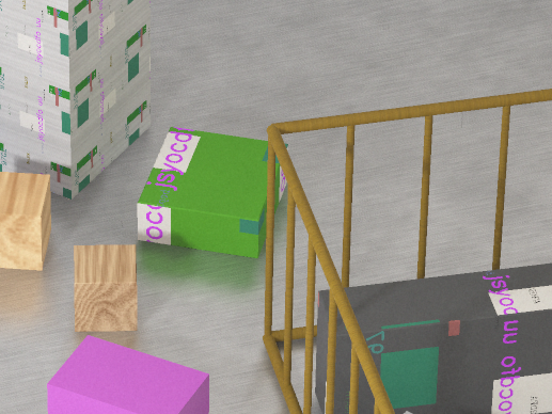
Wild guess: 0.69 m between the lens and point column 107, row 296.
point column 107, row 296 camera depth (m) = 2.17
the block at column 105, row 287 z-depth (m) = 2.17
